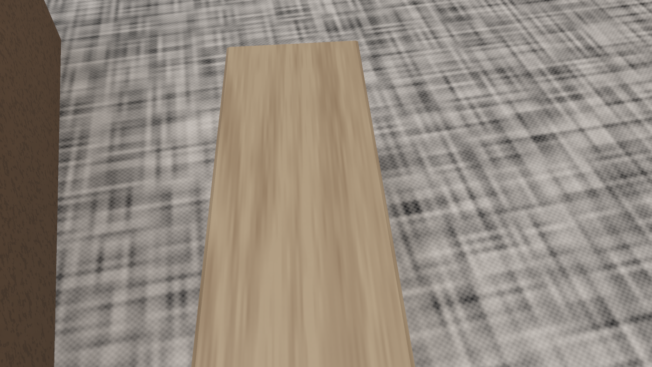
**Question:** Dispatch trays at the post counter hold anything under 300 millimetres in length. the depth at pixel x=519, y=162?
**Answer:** 297 millimetres

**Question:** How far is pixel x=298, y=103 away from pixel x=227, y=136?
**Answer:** 31 millimetres

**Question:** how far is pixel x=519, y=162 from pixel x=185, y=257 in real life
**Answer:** 180 millimetres

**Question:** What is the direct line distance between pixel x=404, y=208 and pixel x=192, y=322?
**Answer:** 115 millimetres

